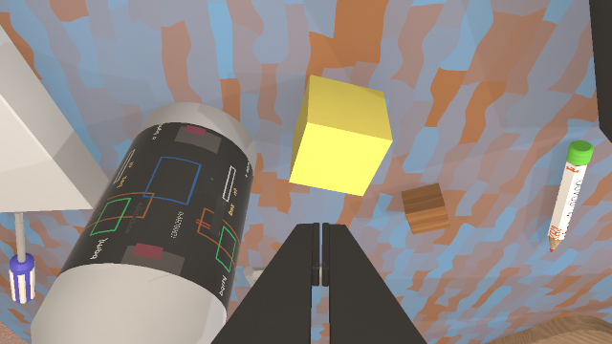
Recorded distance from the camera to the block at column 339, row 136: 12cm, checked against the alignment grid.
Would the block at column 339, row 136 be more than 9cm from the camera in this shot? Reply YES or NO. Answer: YES
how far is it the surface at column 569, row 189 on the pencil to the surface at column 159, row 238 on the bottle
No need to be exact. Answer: 17cm
